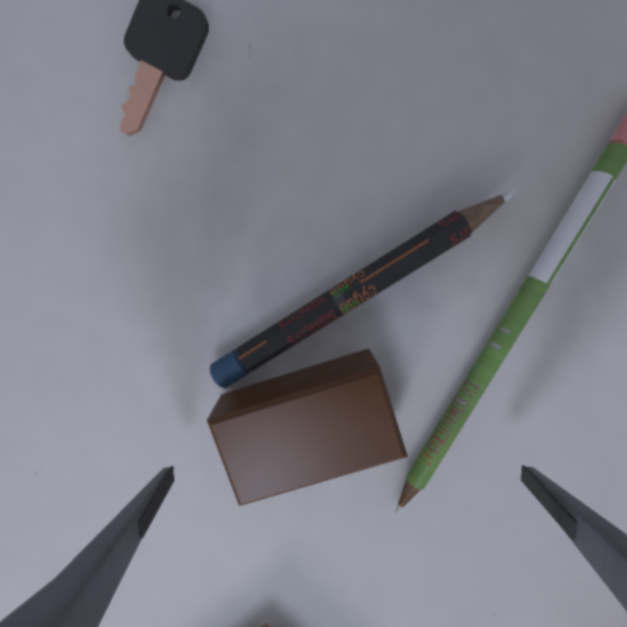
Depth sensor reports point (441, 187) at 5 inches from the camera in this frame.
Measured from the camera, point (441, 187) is 5 inches away.
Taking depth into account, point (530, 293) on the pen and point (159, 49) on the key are 5.2 inches apart.
